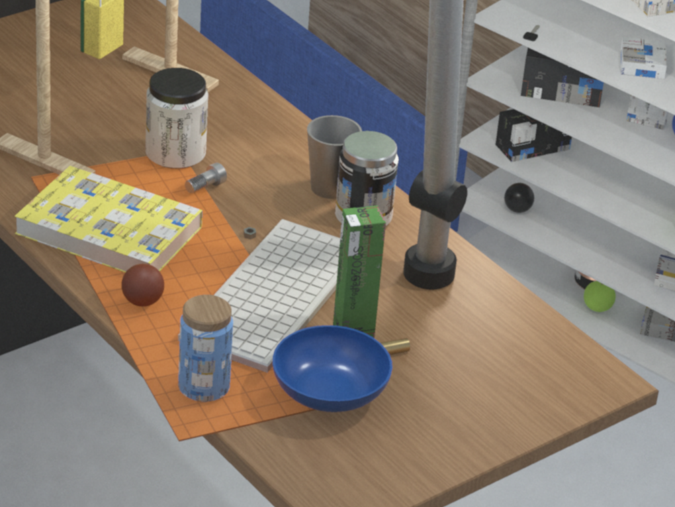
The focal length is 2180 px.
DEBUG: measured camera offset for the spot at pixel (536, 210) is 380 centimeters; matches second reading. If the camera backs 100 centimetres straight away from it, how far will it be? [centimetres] 480
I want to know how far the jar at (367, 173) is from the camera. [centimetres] 278
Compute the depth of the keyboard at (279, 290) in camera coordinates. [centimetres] 270
